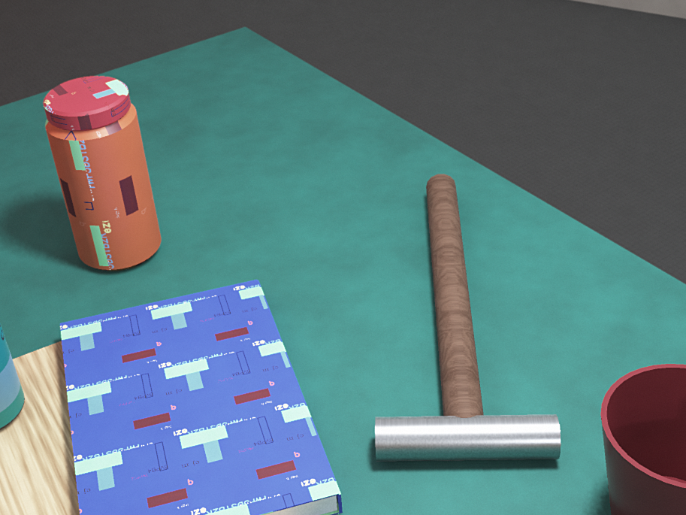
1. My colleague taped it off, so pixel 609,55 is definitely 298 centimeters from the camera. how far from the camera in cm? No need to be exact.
298 centimeters
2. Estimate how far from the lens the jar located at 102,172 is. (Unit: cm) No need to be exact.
72 centimeters
